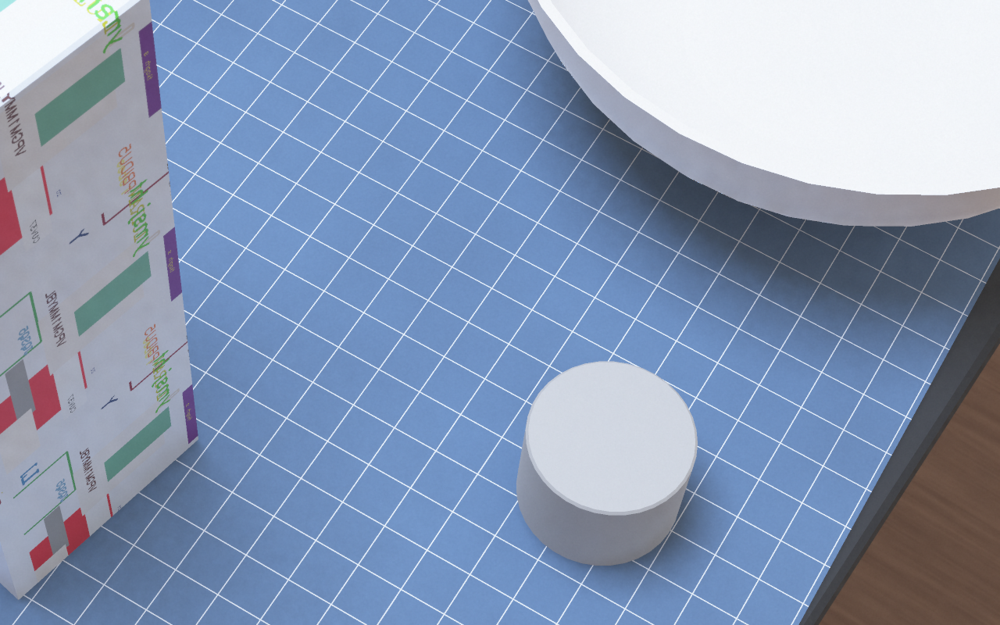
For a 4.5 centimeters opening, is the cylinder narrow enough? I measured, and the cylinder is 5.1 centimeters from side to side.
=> Nope.
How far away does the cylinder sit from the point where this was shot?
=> About 64.8 centimeters.
